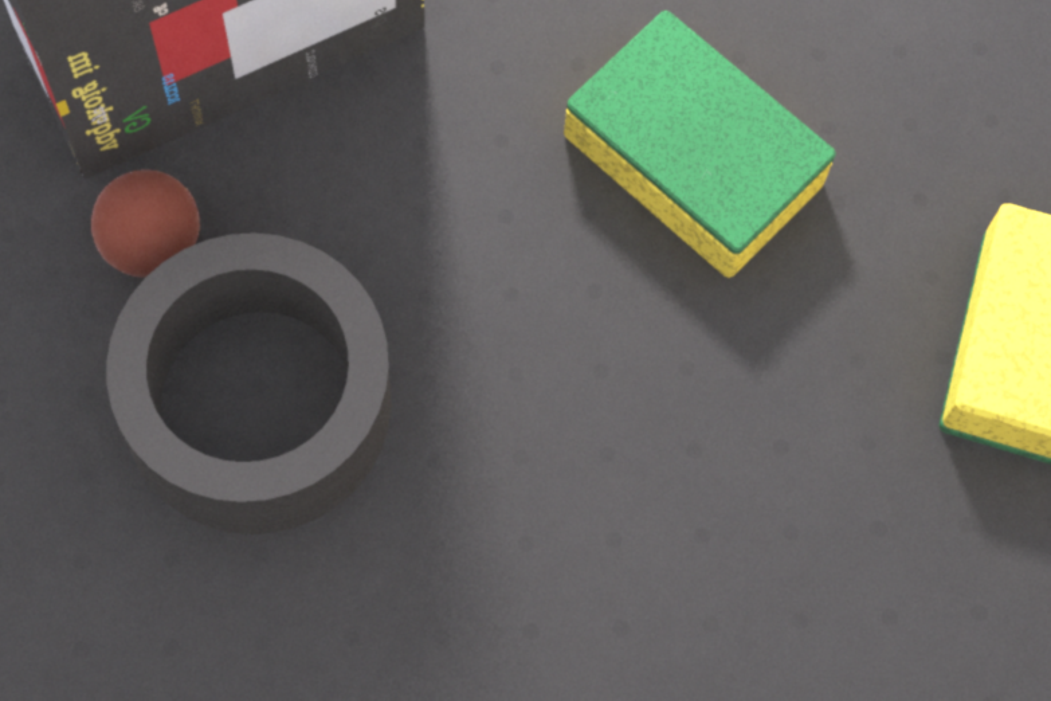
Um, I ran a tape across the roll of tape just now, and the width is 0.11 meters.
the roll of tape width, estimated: 0.11 meters.
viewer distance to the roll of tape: 0.9 meters.
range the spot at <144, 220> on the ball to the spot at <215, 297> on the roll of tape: 0.04 meters.
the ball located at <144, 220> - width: 0.04 meters.
